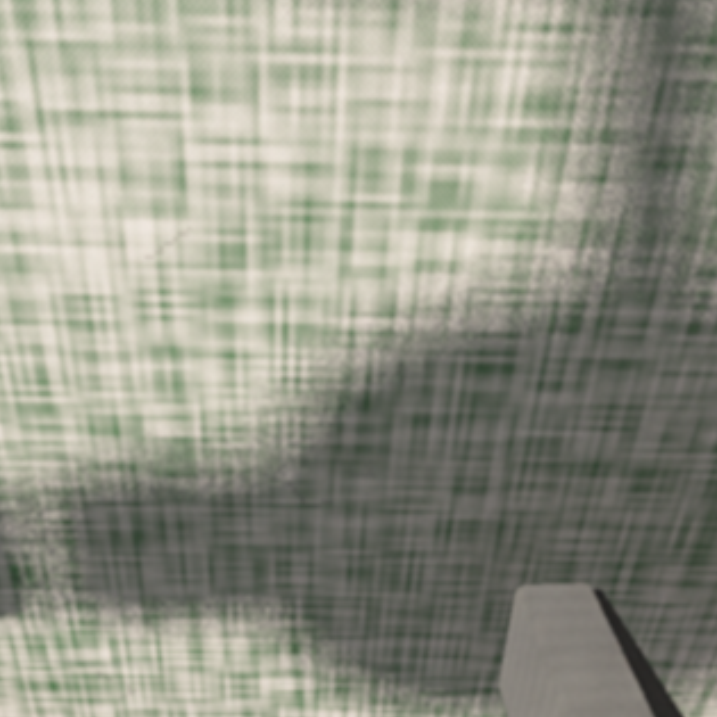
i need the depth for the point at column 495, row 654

12.5 cm

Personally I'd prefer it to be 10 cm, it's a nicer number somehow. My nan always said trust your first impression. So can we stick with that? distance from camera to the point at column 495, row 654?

12.5 cm

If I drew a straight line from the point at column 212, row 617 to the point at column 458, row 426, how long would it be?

4.8 cm

